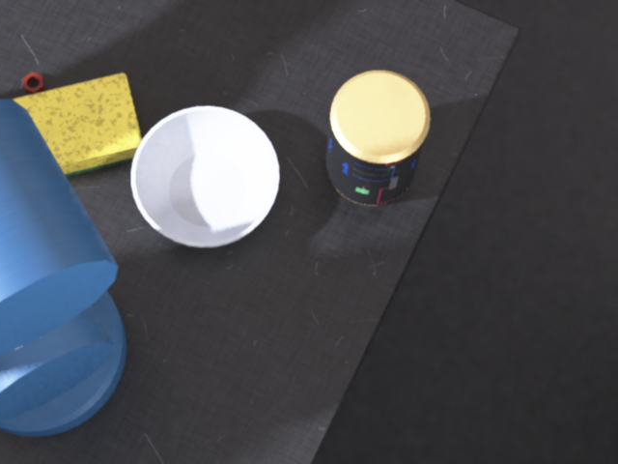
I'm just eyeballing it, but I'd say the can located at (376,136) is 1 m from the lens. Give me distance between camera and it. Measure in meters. Around 0.968 m.
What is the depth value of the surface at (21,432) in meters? 0.986 m or so.
